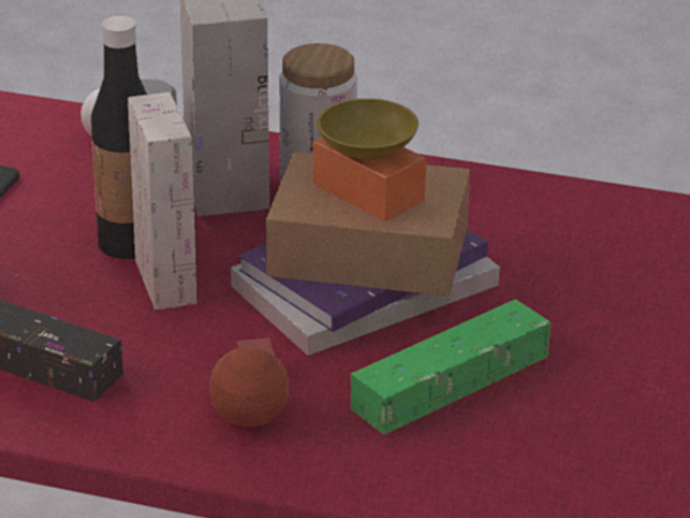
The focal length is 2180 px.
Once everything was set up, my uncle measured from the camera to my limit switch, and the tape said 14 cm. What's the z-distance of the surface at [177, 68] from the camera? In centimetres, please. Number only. 374
